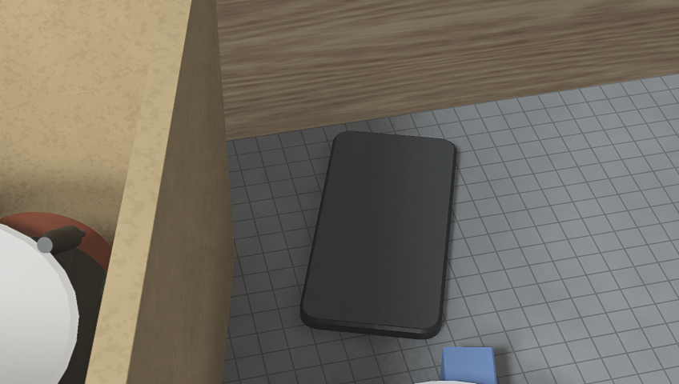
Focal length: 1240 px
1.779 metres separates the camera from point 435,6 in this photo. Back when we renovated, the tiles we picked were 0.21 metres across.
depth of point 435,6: 1.779 metres.
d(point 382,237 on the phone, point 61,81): 0.176 metres.
